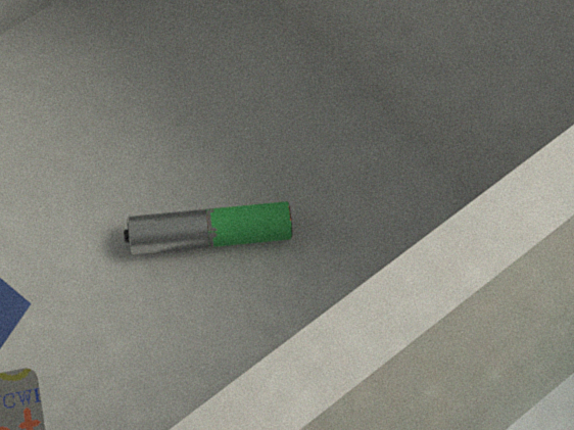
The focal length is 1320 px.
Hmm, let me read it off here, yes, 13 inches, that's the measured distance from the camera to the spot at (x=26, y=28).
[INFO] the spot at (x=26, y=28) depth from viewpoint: 13 inches.
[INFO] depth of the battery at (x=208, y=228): 11.5 inches.
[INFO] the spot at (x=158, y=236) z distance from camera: 11.5 inches.
